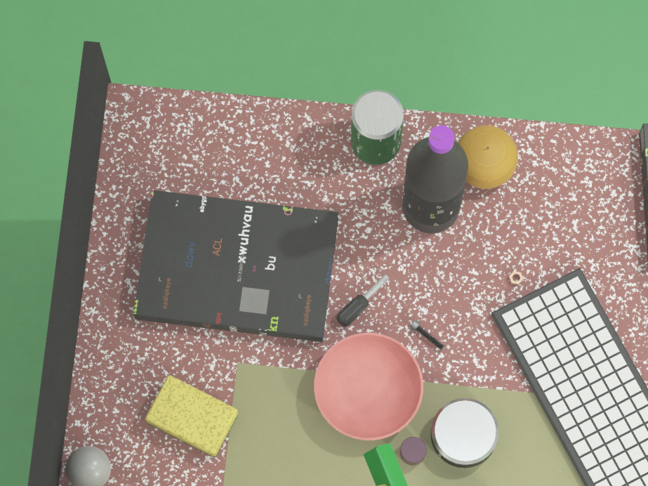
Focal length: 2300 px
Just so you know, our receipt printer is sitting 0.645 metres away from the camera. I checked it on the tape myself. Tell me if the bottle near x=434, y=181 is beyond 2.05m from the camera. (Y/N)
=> Y
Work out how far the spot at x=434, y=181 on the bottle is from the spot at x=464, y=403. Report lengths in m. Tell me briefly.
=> They're about 0.3m apart.
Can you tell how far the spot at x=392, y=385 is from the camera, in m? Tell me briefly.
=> 2.94m, roughly.
